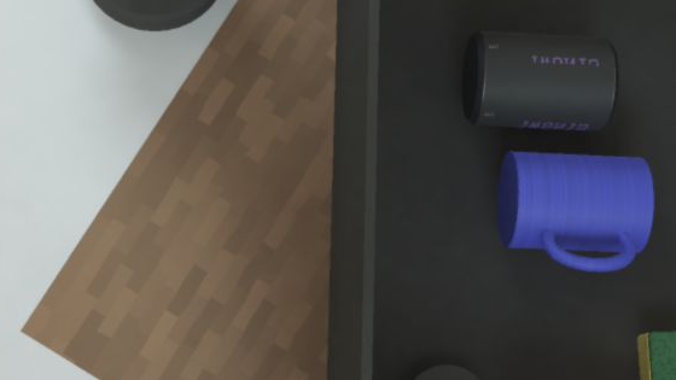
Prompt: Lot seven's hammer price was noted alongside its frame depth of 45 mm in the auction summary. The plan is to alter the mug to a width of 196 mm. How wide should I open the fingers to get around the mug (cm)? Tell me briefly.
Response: About 11.9 centimeters across.

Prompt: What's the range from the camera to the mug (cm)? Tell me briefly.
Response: Somewhere near 104 centimeters.

